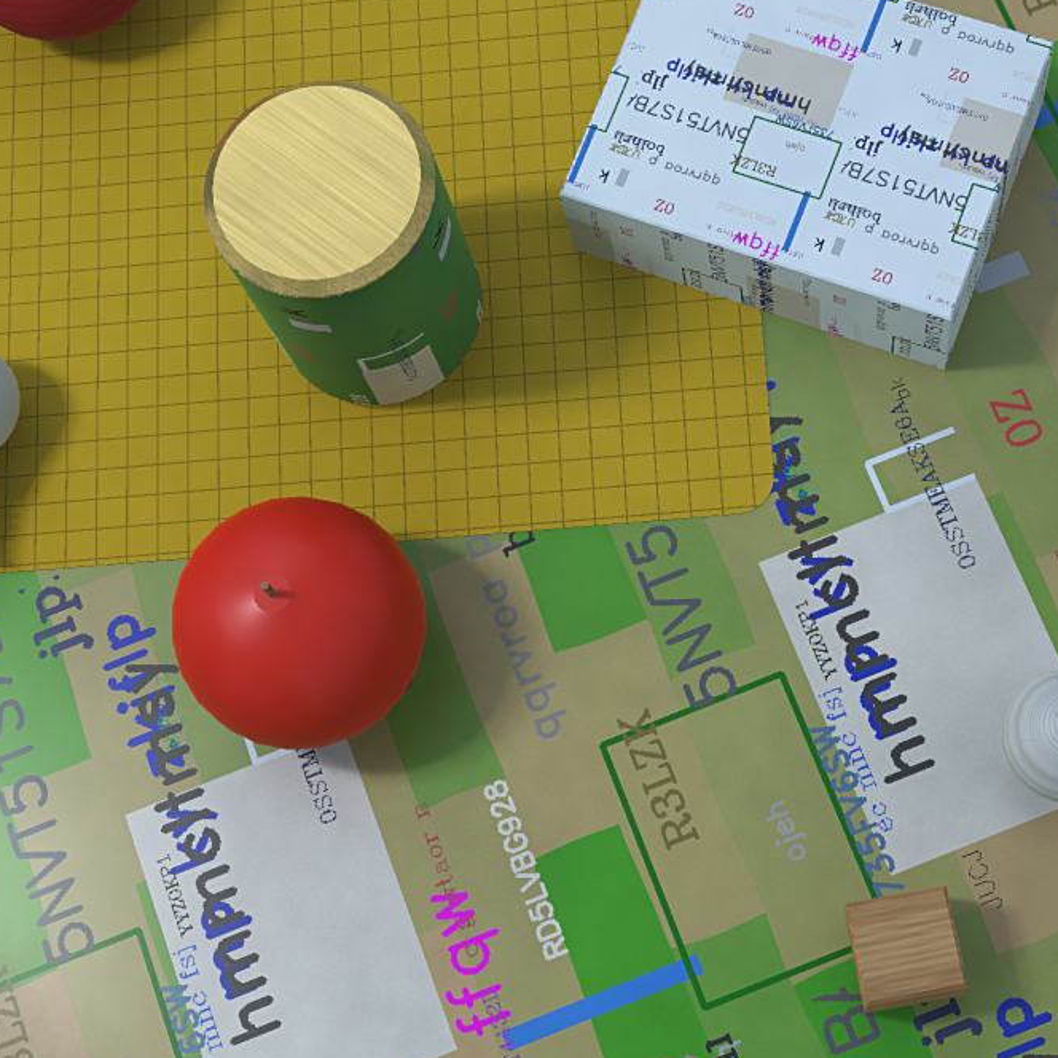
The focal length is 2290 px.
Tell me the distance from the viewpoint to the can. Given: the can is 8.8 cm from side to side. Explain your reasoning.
True span ≈ 8.8 cm (given)
Opposite edges: (247, 293), (447, 193)
Span in pixels = √((447 - 247)² + (293 - 193)²) = 224 px
Distance = focal length · true span / span in pixels = 2290 · 8.8 / 224 = 90.0 cm
